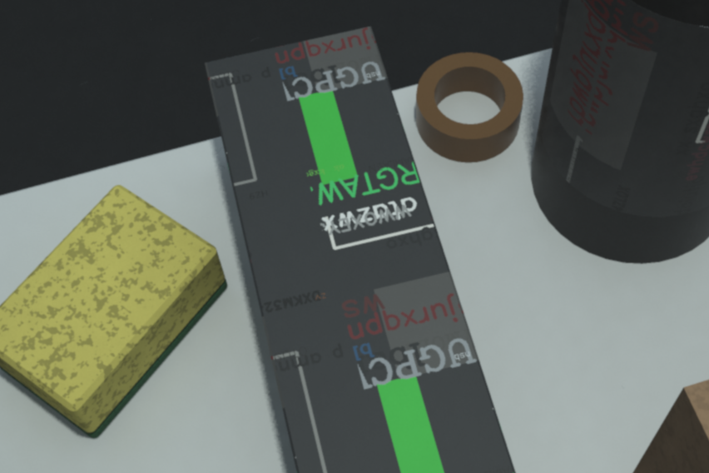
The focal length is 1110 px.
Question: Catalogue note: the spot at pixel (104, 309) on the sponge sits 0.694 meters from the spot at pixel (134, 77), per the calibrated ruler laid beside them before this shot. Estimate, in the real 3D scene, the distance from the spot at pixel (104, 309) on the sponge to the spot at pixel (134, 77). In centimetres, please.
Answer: 69.4 cm

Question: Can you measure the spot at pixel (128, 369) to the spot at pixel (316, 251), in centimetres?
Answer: 6.8 cm

